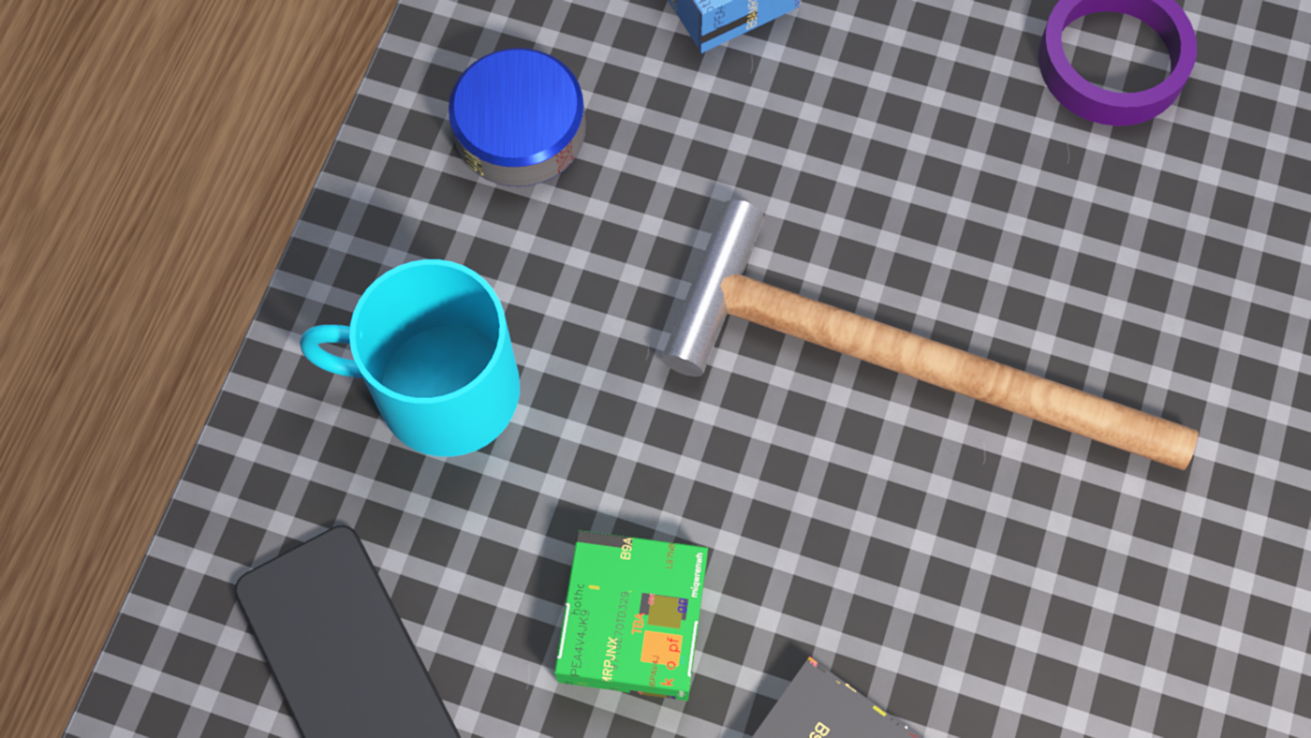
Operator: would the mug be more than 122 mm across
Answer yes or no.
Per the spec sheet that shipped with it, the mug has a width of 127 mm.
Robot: yes
